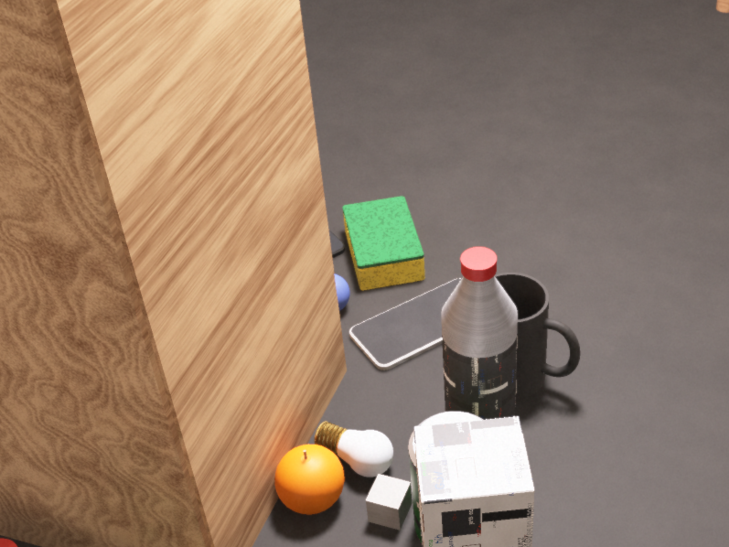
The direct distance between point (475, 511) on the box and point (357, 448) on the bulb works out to 26 cm.
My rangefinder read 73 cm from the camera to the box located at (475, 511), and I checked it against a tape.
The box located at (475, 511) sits 73 cm from the camera.
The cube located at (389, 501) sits 95 cm from the camera.
